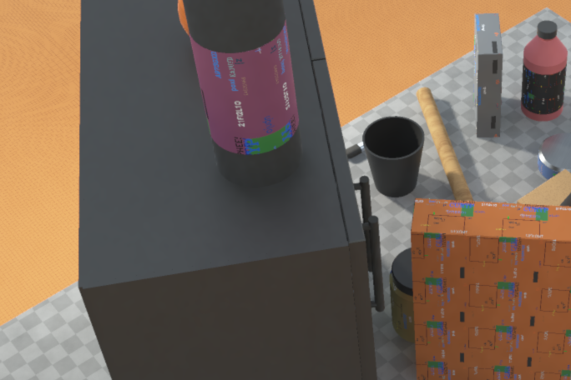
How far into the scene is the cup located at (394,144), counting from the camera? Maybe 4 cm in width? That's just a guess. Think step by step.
Physical size ≈ 7.8 cm
Endpoints: (366, 156), (421, 156)
Size in pixels = 421 − 366 = 55 px
Focal length ≈ 1190 px
Distance from the camera = focal length × physical size ÷ size in pixels = 1190 × 7.8 ÷ 55 = 168.8 cm
